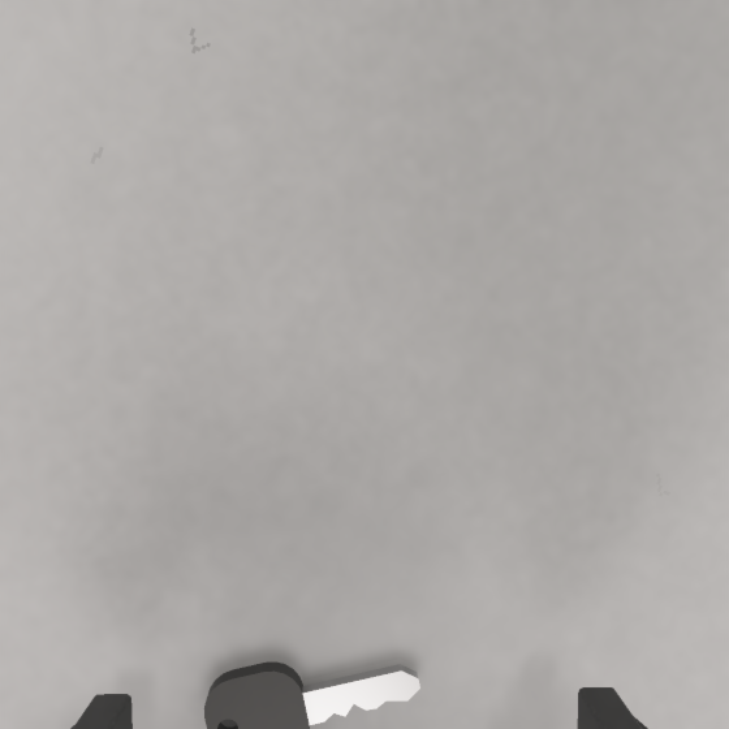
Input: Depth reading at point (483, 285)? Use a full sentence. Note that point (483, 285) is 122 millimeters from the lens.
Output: Relative to the camera, point (483, 285) sits at a depth of 122 millimeters.
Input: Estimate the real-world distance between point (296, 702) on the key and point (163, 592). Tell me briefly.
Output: Straight-line distance, point (296, 702) on the key to point (163, 592): 33 millimeters.
